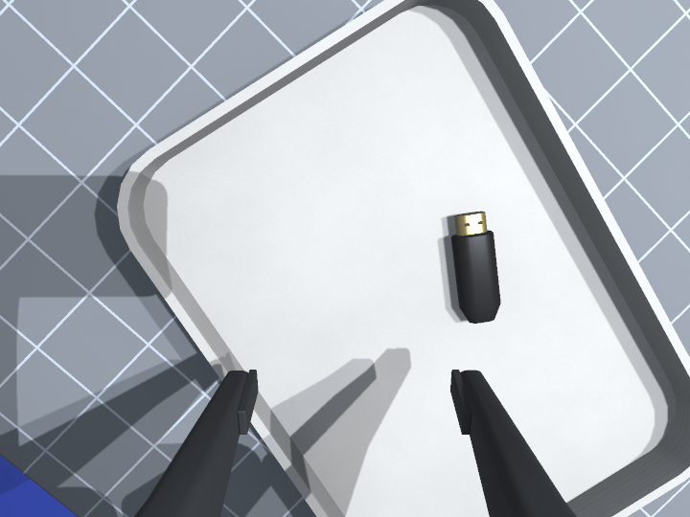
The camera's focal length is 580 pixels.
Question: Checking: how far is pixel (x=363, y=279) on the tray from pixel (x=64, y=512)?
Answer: 1.094 meters

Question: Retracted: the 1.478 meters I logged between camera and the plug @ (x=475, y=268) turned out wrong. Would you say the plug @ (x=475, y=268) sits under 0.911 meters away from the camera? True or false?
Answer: true

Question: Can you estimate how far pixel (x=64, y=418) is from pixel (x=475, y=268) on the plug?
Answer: 0.167 meters

